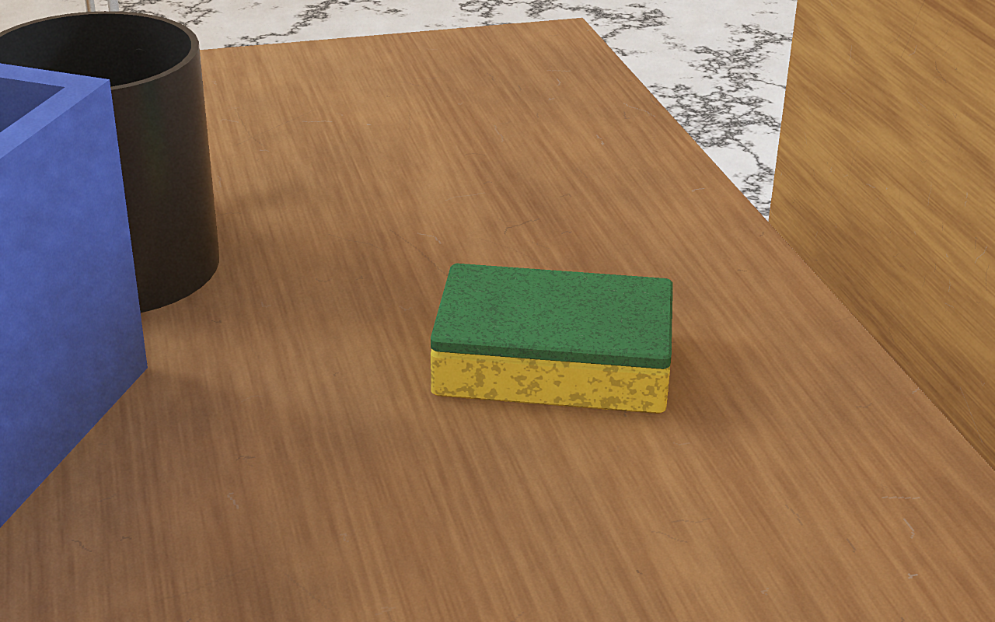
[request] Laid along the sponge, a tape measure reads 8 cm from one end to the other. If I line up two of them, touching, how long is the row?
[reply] 16 cm
